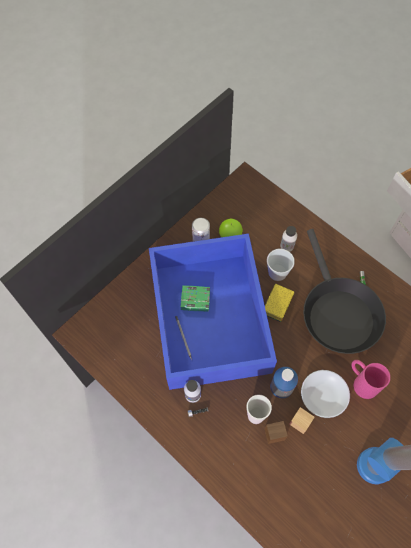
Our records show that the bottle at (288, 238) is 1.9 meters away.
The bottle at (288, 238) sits 1.9 meters from the camera.
